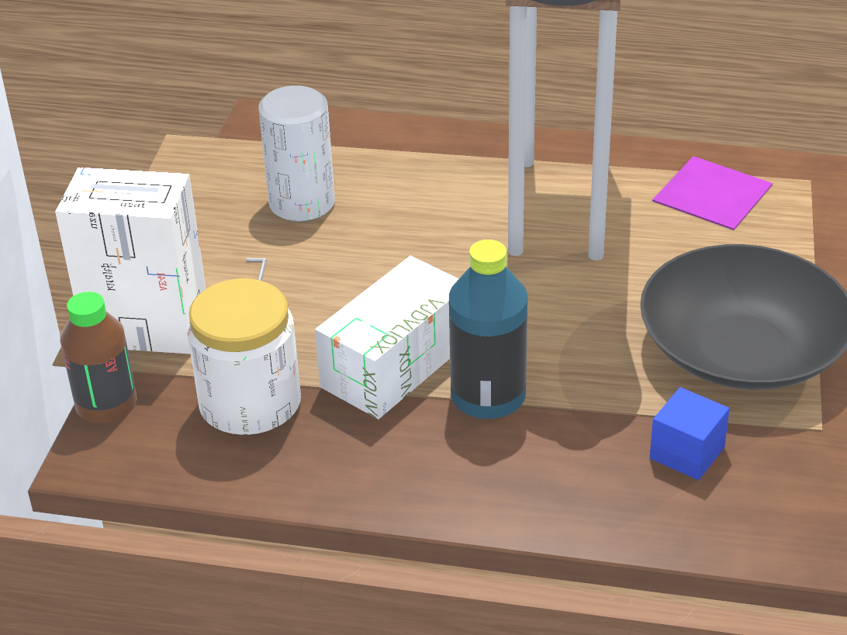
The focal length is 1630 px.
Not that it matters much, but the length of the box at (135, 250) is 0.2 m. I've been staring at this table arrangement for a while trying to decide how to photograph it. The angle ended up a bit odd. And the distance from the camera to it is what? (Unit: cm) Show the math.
True size ≈ 20.0 cm, as given
Opposite edges: (119, 170), (145, 350)
Size in pixels = √((145 − 119)² + (350 − 170)²) = 182 px
Depth = focal length × true size ÷ size in pixels = 1630 × 20.0 ÷ 182 = 179.1 cm
